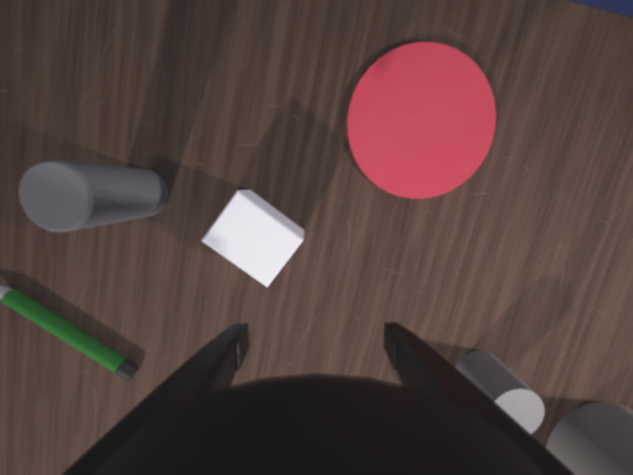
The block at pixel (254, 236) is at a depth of 18 cm.
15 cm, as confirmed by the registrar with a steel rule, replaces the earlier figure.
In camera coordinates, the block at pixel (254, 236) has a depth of 15 cm.
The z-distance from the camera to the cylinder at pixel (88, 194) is 11.4 cm.
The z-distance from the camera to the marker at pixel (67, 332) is 18.3 cm.
